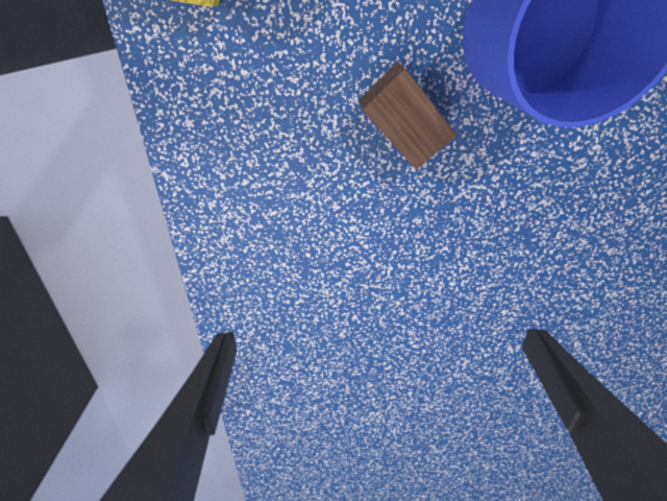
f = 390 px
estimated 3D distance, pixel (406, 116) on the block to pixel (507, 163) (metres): 0.109
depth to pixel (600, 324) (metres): 0.417
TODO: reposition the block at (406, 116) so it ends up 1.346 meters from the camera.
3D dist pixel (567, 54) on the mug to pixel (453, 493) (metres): 0.622
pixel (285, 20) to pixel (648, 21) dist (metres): 0.216
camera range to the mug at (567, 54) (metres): 0.272
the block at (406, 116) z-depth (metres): 0.264
